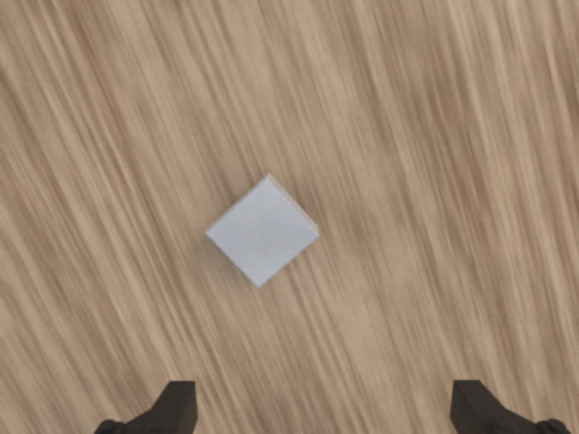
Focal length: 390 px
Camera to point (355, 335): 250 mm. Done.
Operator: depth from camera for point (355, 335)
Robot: 250 mm
